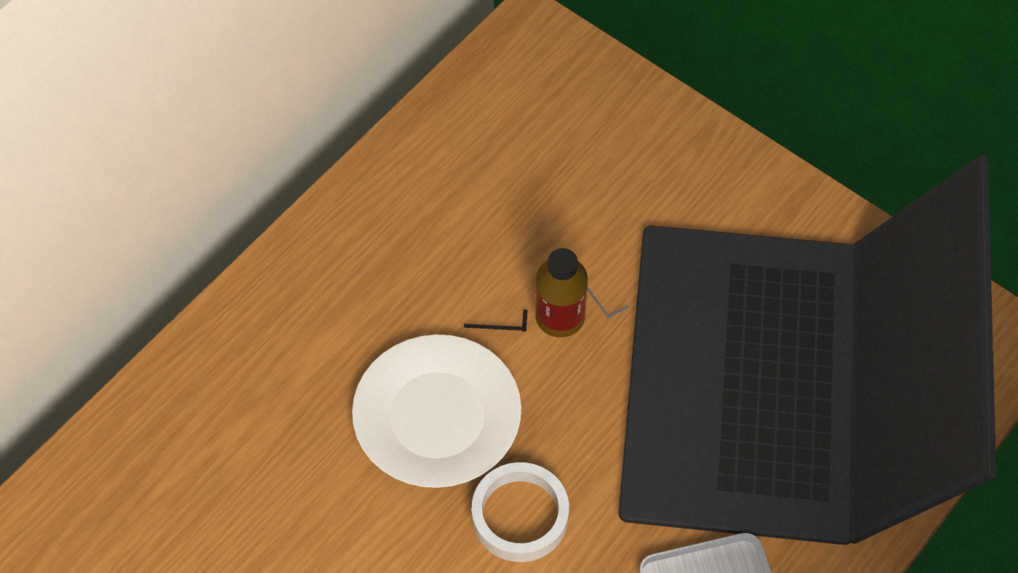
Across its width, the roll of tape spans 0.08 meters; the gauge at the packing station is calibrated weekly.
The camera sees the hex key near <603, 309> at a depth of 1.58 meters.
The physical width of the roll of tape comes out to 0.08 meters.
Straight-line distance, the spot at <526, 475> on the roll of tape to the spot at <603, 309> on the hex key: 0.18 meters.
